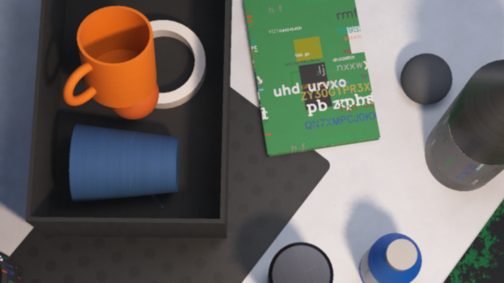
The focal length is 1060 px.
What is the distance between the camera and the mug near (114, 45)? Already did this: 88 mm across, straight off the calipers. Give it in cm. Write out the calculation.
True size = 8.8 cm (from the question)
Endpoints: (80, 55), (155, 58)
Size in the image = sqrt((155 - 80)^2 + (58 - 55)^2) = 75 px
Distance = focal length * true size / size in the image = 1060 * 8.8 / 75 = 124.4 cm
